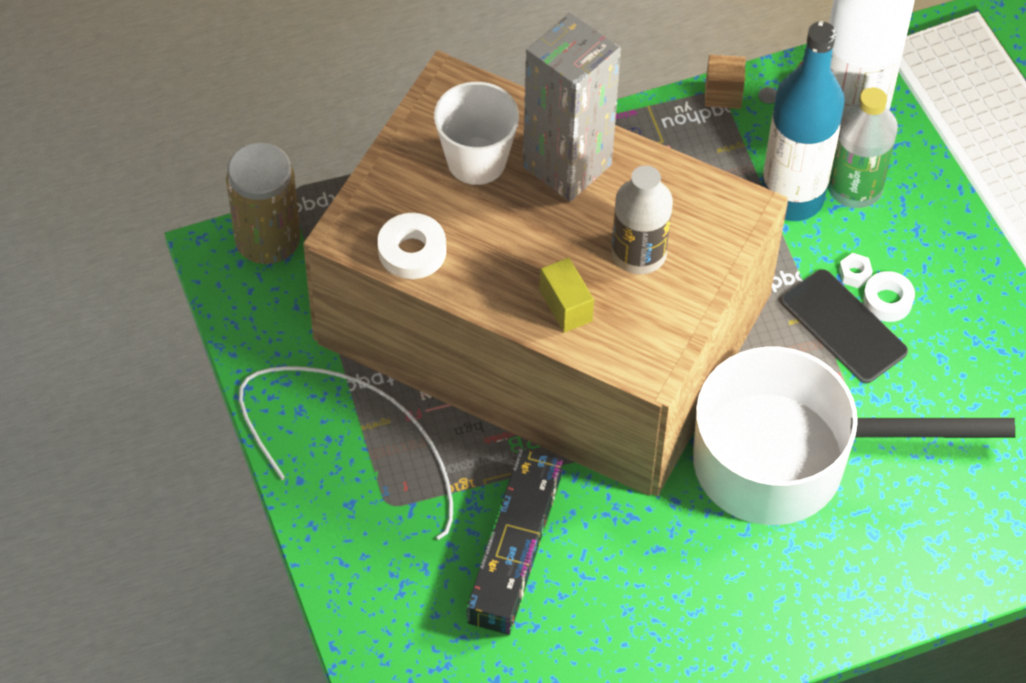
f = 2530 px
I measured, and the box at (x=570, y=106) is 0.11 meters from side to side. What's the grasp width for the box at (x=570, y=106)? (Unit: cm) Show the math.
True size ≈ 11.0 cm (given)
Answer: 11.0 cm
